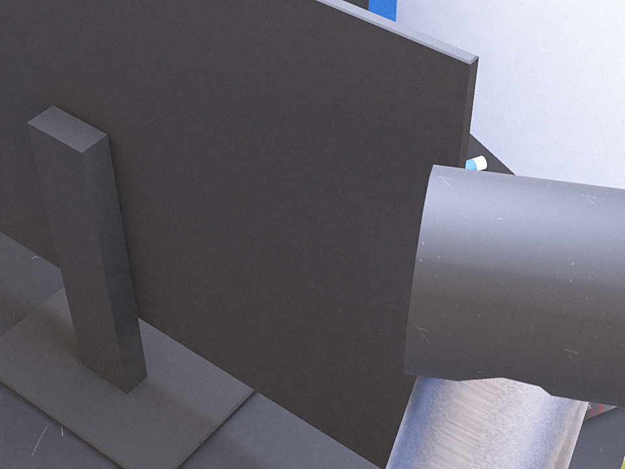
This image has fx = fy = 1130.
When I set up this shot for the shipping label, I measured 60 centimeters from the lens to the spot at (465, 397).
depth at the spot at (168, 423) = 126.6 centimeters
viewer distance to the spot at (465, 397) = 60 centimeters
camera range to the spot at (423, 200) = 83.9 centimeters
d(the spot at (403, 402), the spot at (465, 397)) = 41.7 centimeters
